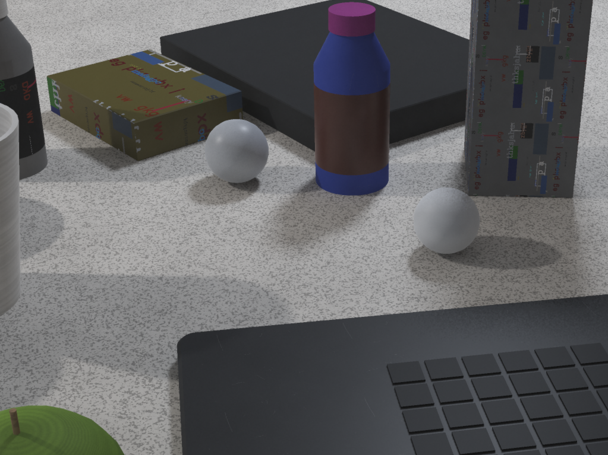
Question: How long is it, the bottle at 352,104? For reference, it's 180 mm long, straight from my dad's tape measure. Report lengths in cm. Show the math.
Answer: Physical size = 18.0 cm (given)
Answer: 18.0 cm
